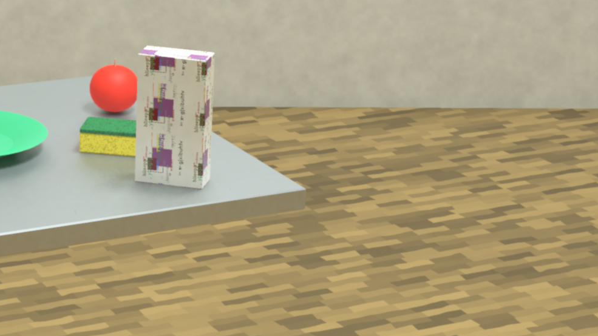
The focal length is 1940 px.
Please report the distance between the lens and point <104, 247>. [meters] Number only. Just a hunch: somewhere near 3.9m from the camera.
4.23
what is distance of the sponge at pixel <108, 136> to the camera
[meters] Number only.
2.57
